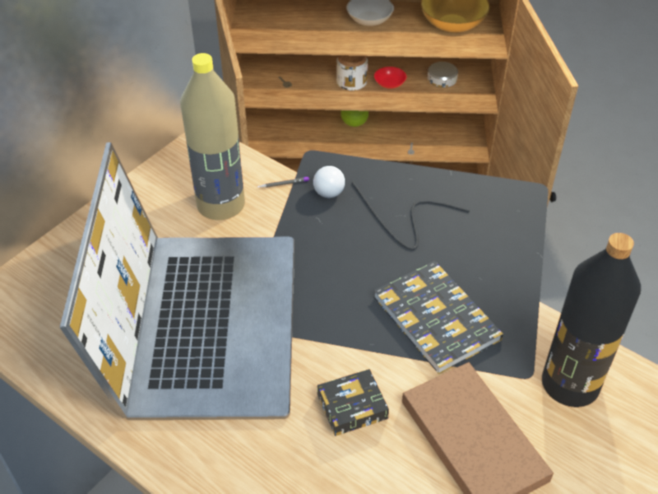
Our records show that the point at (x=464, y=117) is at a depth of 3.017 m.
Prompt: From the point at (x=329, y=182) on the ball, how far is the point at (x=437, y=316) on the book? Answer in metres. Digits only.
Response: 0.369

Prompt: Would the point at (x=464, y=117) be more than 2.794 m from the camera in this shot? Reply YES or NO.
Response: YES

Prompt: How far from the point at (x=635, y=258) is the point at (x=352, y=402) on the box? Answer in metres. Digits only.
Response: 1.745

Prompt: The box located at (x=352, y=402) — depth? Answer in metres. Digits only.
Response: 1.414

